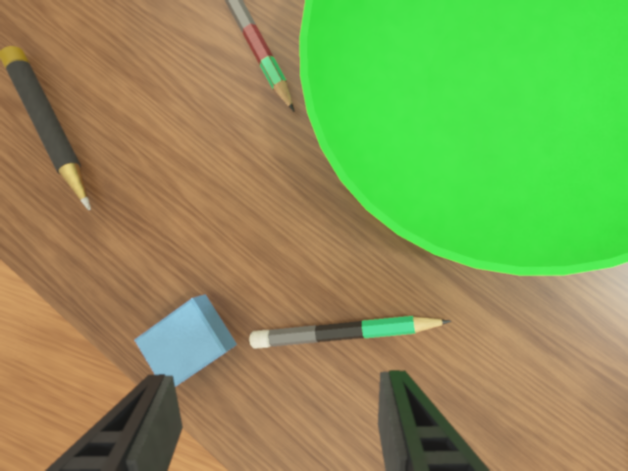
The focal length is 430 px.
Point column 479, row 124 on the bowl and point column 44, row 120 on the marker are 23.1cm apart.
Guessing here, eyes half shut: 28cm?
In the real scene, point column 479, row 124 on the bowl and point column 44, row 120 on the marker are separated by 23.1cm, point to point.
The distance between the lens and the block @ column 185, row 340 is 21.6cm.
